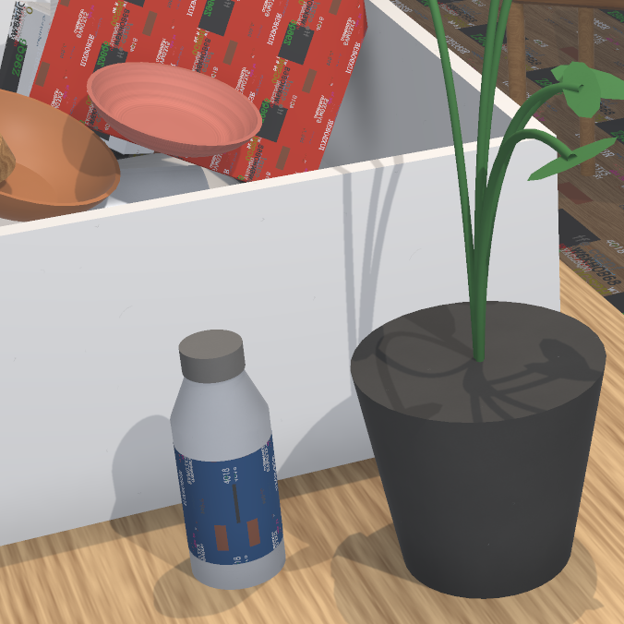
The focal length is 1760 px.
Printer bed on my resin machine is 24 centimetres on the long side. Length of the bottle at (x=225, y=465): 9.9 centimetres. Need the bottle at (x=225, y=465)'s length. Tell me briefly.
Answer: 9.9 centimetres.
